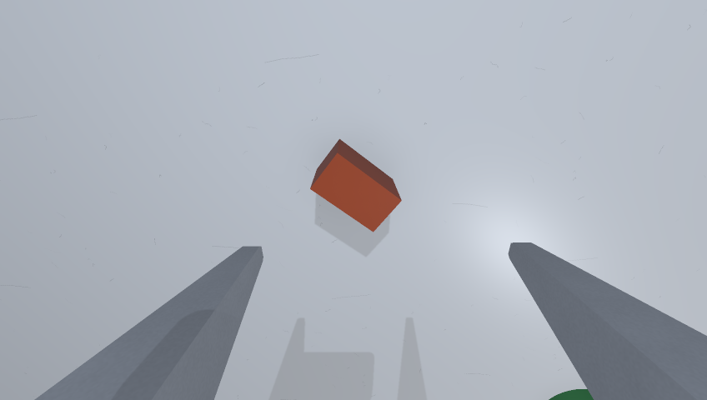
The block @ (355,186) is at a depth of 21.2cm.
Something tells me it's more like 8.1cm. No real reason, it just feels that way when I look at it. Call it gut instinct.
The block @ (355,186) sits 21.2cm from the camera.
